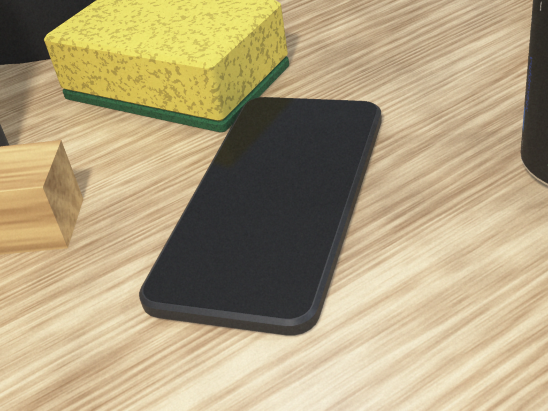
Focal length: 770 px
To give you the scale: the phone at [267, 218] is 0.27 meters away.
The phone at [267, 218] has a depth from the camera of 0.27 meters.
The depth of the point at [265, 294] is 0.242 meters.
